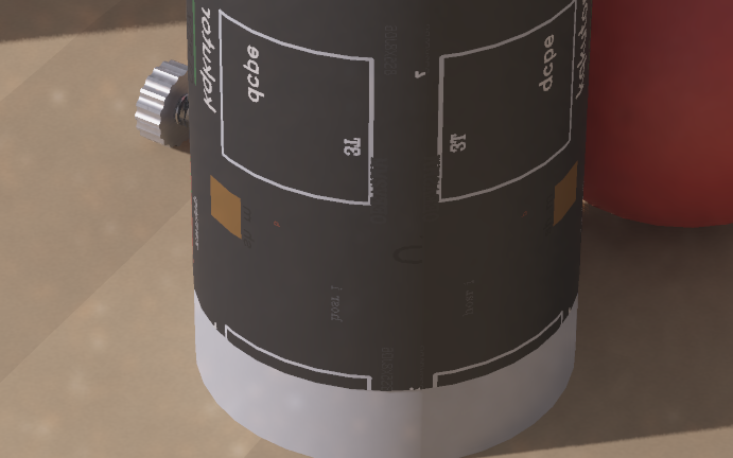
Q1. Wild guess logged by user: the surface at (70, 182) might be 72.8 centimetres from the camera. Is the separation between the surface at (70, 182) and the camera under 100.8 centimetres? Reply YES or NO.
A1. YES

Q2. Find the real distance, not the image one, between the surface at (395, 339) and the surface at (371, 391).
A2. 1.1 centimetres

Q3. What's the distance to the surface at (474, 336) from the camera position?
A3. 57.6 centimetres

